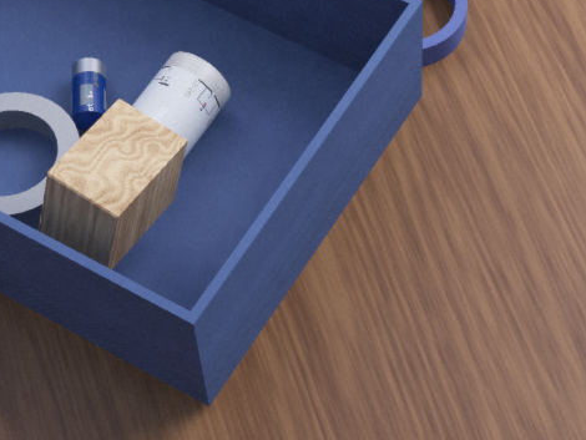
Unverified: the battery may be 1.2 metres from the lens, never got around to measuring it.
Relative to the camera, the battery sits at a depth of 1.5 metres.
